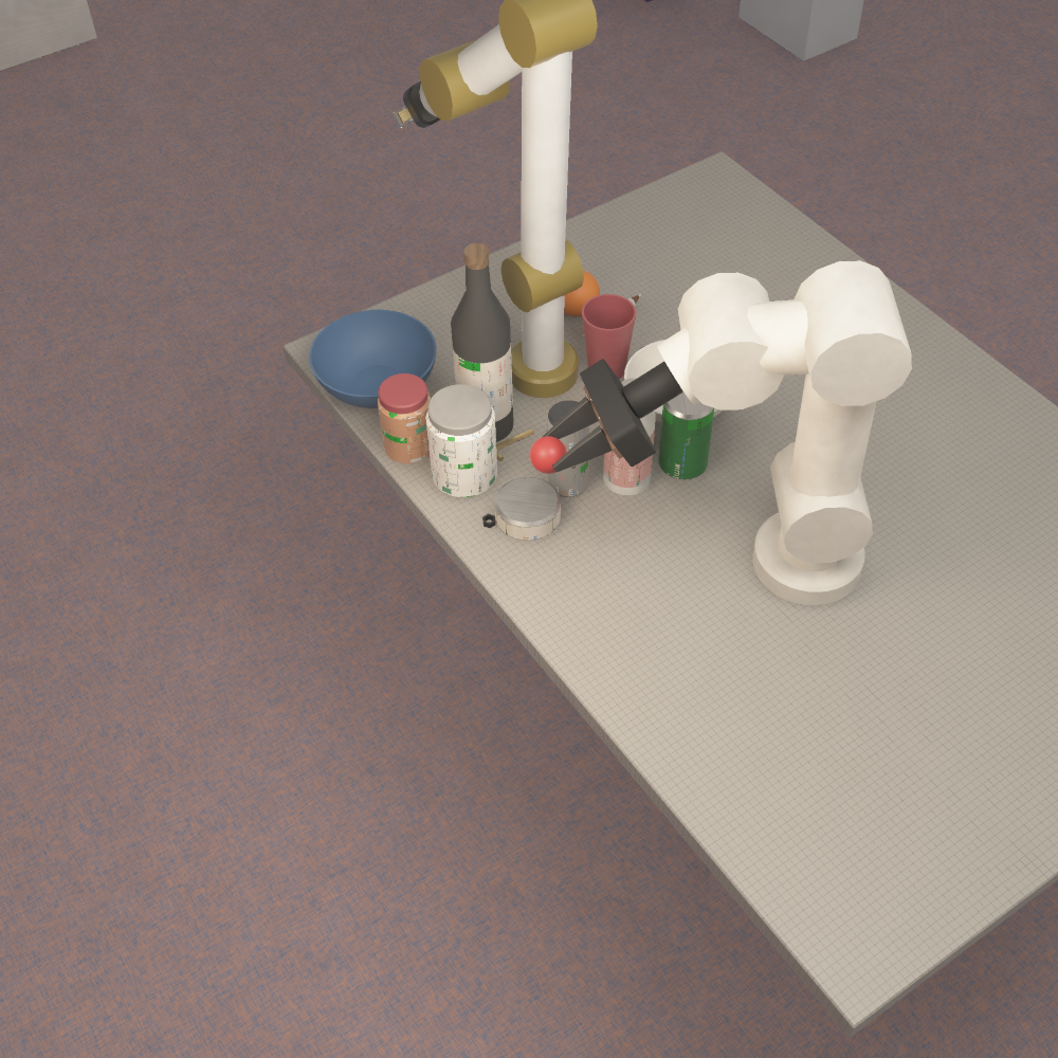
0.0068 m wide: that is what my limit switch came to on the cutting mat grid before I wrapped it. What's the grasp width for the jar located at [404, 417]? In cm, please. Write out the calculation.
Depth ≈ 182.2 cm
Endpoints: (380, 418), (425, 418)
Size in pixels = 425 - 380 = 45 px
Focal length ≈ 1400 px
Actual size = depth · size in pixels / focal length = 182.2 · 45 / 1400 = 5.9 cm
